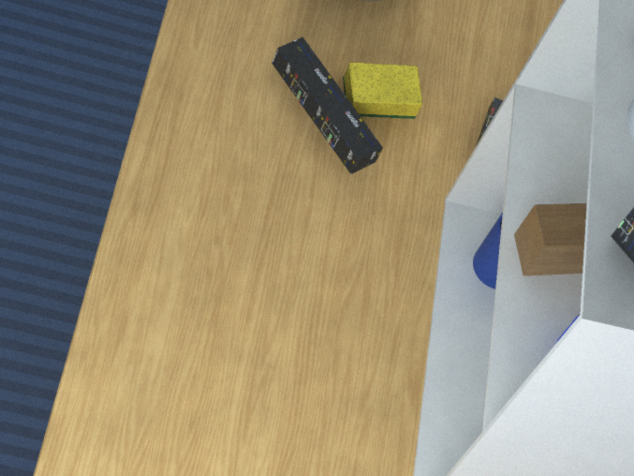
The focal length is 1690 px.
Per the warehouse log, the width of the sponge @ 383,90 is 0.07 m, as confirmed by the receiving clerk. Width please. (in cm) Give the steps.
Real size ≈ 7.0 cm (from the question)
No estimate is needed, so the answer is 7.0 cm.
